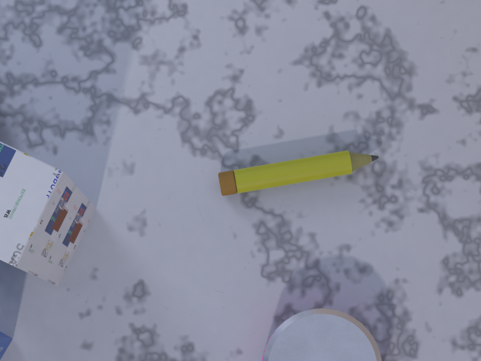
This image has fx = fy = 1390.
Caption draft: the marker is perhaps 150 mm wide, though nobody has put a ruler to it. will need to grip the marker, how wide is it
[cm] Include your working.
Depth ≈ 101.3 cm
Opposite edges: (297, 159), (301, 182)
Span in pixels = √((301 − 297)² + (182 − 159)²) = 23 px
Actual span = depth × span in pixels / focal length = 101.3 × 23 / 1390 = 1.7 cm
